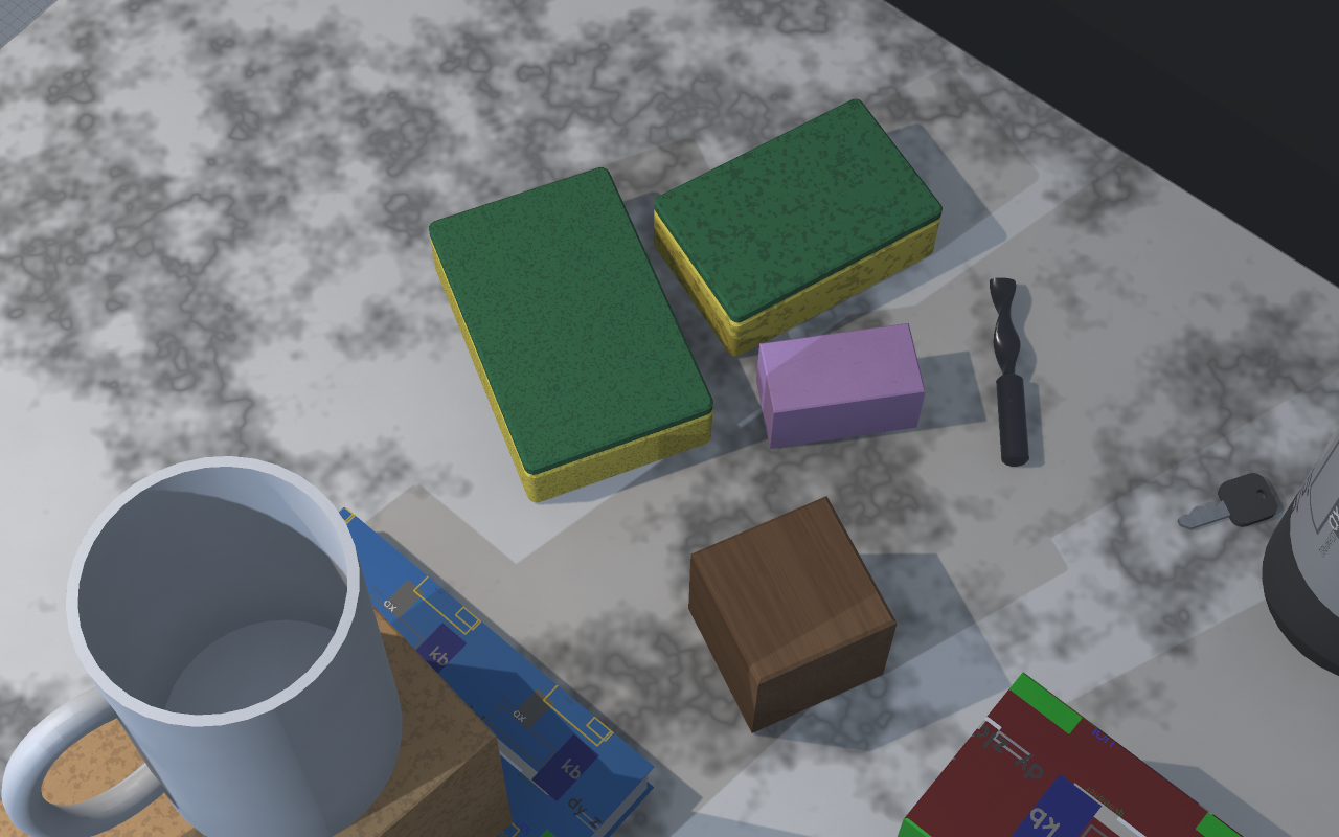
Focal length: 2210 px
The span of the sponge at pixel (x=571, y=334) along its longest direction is 4.6 inches.
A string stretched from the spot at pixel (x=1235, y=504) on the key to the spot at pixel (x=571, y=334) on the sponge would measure 10 inches.
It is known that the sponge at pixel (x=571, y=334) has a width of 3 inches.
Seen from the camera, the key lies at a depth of 32.5 inches.
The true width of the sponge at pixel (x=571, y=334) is 3 inches.
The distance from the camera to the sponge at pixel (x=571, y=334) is 32.4 inches.
